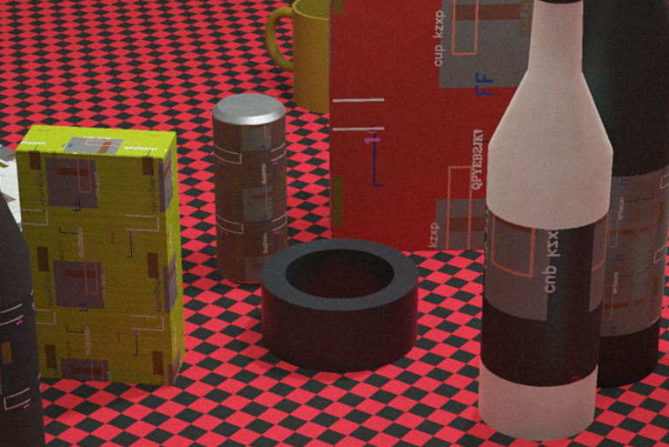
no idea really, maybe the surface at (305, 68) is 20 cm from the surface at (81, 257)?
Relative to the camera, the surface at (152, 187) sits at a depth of 121 cm.
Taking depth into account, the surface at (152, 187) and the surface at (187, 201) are 33 cm apart.
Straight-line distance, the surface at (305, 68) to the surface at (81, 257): 50 cm.
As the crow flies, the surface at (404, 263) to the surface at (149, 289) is 19 cm.
